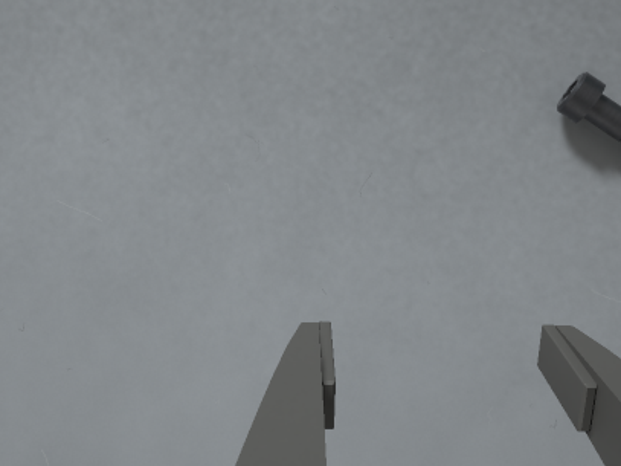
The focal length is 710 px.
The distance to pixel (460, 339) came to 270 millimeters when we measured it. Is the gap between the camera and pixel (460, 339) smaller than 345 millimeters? yes
